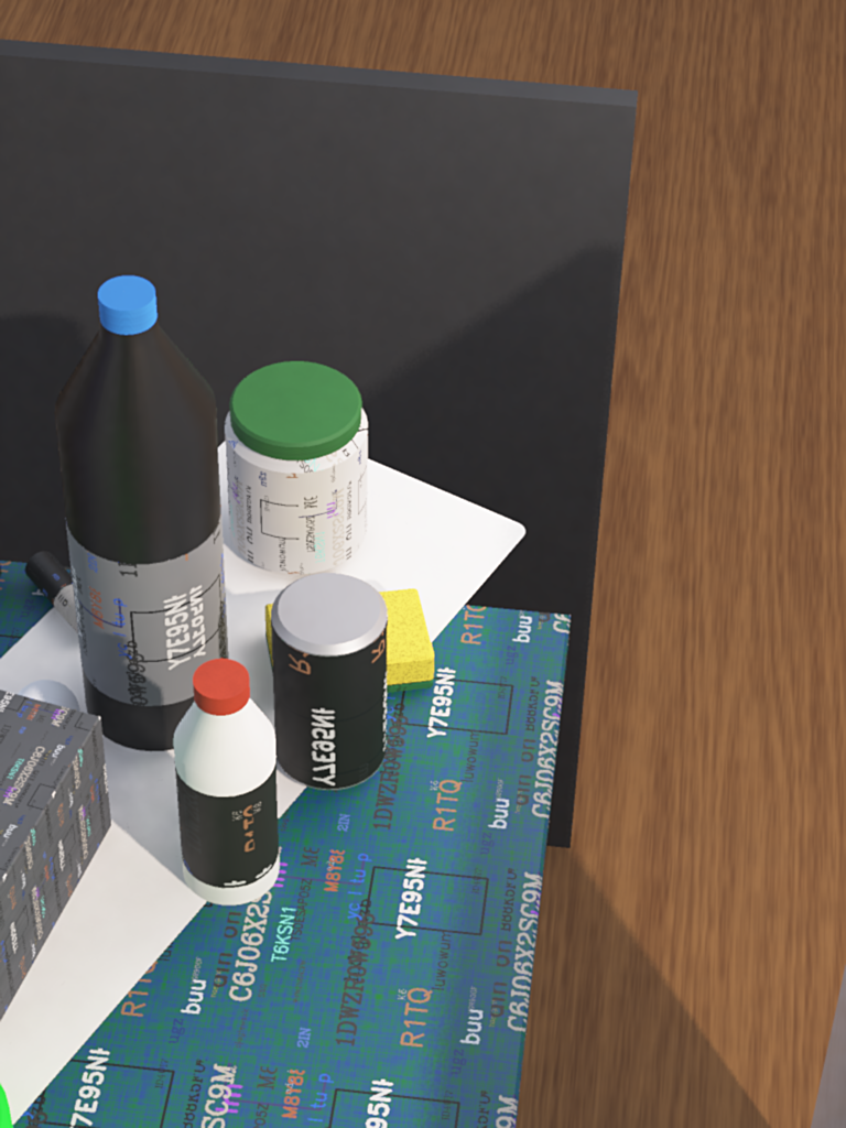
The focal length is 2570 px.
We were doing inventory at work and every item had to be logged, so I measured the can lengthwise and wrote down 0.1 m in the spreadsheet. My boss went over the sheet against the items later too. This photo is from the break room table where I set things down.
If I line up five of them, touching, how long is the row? 0.5 m
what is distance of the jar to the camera 1.2 m
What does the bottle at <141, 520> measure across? 0.06 m
